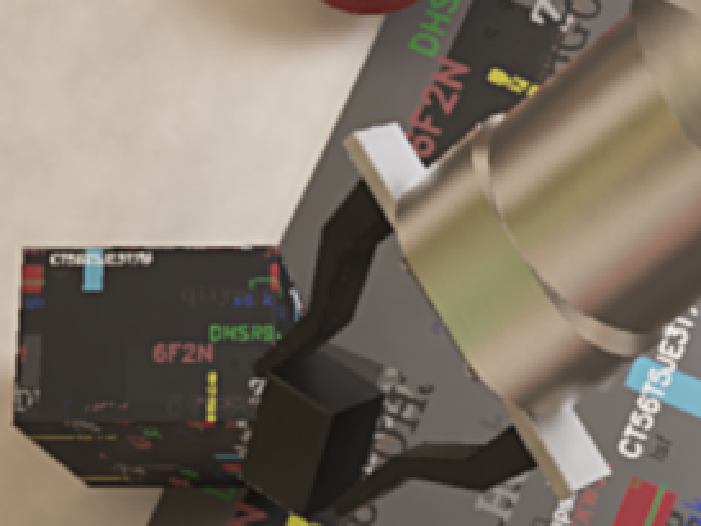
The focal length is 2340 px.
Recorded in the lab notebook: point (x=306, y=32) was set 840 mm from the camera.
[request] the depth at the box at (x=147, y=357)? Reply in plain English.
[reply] The camera is 689 mm from the box at (x=147, y=357).
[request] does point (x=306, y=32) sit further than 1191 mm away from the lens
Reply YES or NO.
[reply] NO.
